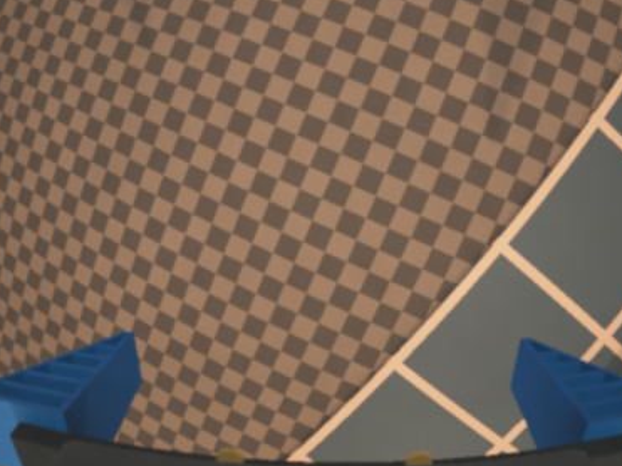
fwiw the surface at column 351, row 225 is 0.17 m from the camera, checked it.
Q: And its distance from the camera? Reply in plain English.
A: From what you told me, 0.17 m.
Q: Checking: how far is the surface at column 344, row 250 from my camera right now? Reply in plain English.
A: It's 0.17 m away.
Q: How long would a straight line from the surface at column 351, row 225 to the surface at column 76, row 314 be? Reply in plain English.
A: I get 0.13 m.
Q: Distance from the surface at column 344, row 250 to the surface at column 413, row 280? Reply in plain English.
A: 0.03 m
